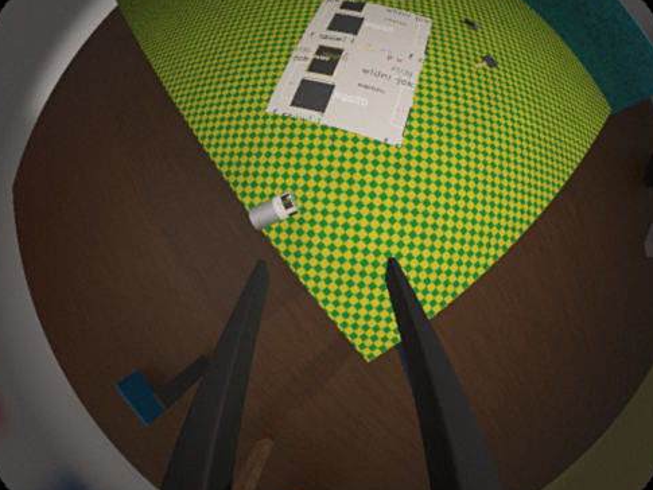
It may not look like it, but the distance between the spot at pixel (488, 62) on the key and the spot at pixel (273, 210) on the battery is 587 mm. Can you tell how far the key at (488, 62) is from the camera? About 378 mm.
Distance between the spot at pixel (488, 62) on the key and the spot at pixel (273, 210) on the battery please 587 mm.
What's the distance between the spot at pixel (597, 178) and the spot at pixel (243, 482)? About 4247 mm.
